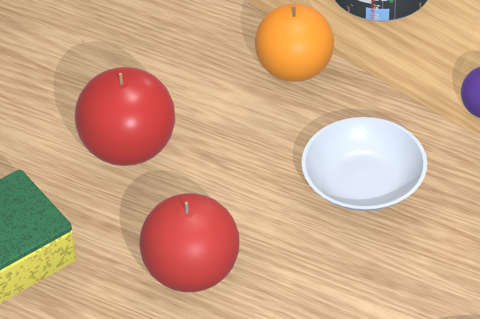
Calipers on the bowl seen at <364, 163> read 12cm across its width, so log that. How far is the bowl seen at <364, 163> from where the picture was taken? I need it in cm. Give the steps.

Real size = 12.0 cm (given)
Edges: (302, 164), (426, 164)
Size in pixels = 426 - 302 = 124 px
Focal length ≈ 1870 px
Distance from the camera = focal length · real size / size in pixels = 1870 · 12.0 / 124 = 181.0 cm
